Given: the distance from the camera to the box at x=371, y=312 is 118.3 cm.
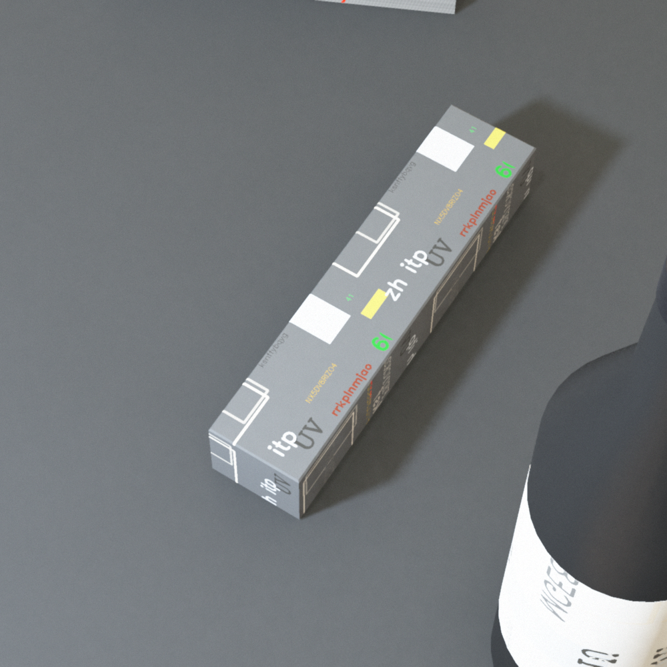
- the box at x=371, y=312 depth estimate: 118.3 cm
